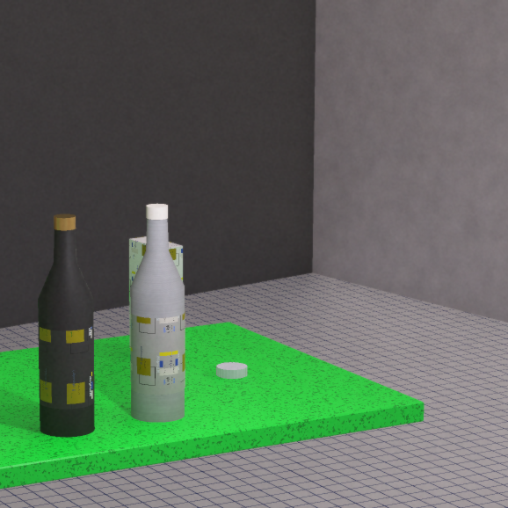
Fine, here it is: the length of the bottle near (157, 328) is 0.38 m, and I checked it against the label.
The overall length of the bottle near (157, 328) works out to 0.38 m.
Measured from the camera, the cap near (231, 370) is 4.31 m away.
